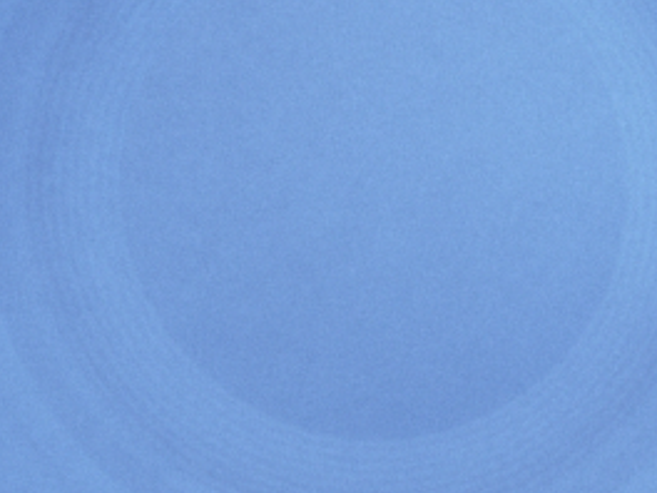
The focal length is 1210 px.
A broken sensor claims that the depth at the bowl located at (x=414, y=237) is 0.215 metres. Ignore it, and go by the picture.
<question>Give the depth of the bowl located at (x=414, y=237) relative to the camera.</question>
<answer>0.191 metres</answer>
